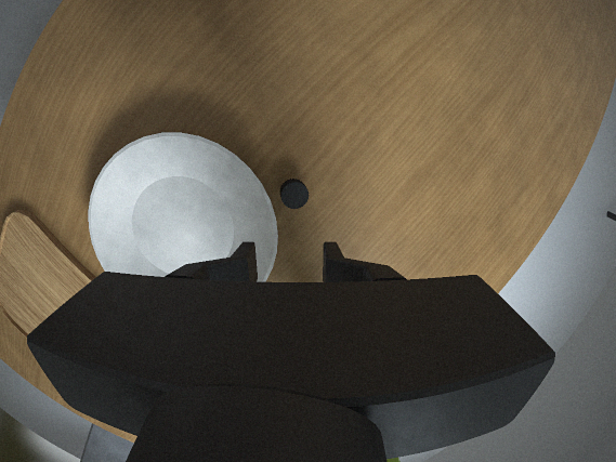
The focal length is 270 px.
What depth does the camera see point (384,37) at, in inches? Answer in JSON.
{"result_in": 7.6}
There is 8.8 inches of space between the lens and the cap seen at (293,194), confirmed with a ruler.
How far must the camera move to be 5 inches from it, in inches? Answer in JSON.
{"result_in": 3.8}
